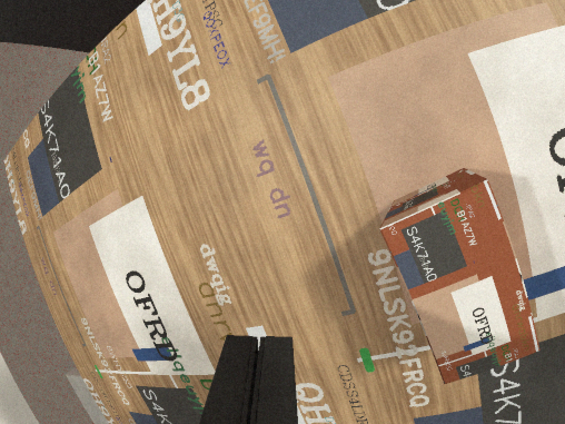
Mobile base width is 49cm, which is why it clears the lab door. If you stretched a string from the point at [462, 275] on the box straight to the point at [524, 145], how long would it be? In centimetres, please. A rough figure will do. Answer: 10cm.
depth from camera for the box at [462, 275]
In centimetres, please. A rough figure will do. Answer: 12cm.
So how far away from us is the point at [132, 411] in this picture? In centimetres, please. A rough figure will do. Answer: 37cm.
